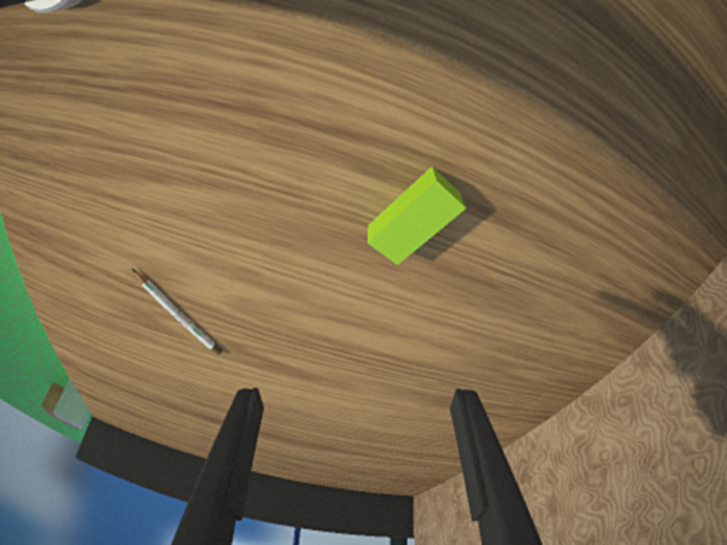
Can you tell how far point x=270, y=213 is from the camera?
approx. 9.9 inches

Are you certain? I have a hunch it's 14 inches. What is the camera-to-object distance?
approx. 9.9 inches

